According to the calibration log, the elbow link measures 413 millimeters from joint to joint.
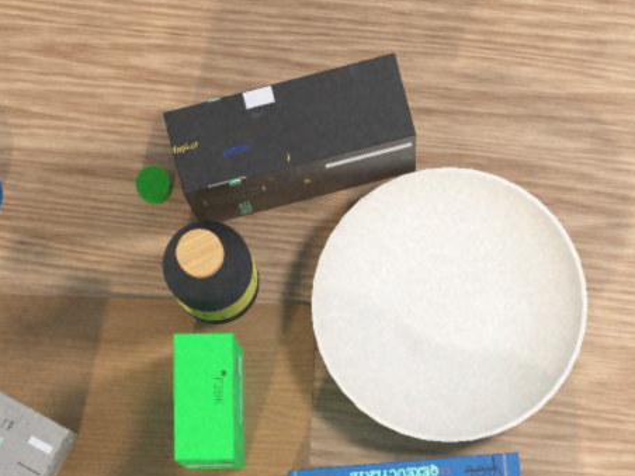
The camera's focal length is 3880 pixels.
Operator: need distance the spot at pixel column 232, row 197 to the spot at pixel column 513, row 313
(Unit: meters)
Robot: 0.24 m
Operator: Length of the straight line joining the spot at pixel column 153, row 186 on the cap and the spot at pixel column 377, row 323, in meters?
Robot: 0.18 m
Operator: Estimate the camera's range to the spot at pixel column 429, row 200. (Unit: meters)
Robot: 2.72 m
